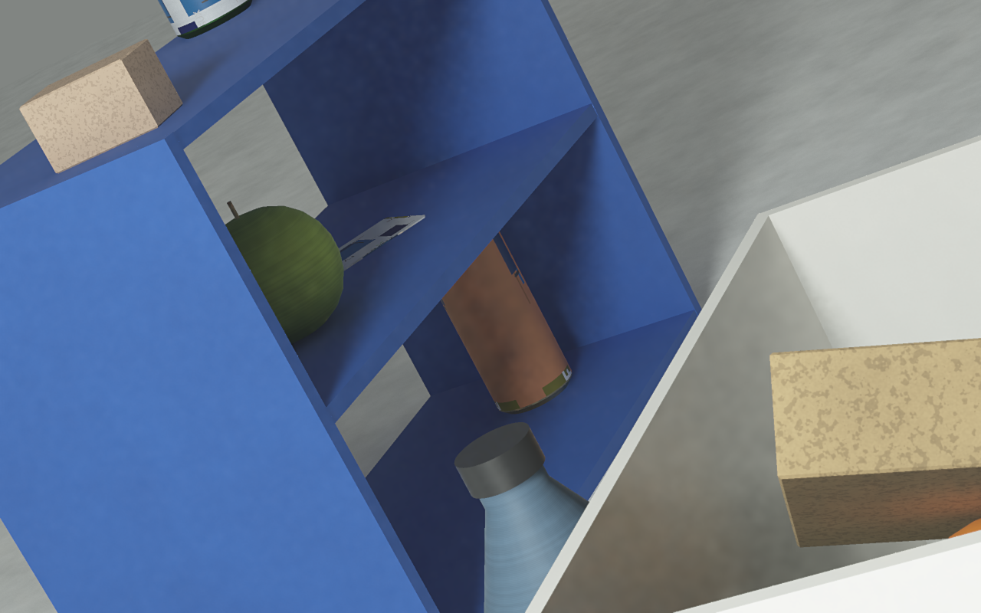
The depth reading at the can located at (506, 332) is 56.7 inches.
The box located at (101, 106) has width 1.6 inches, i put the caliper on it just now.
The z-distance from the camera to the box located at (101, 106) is 44.3 inches.
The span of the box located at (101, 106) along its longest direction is 2.8 inches.
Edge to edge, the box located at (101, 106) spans 1.6 inches.
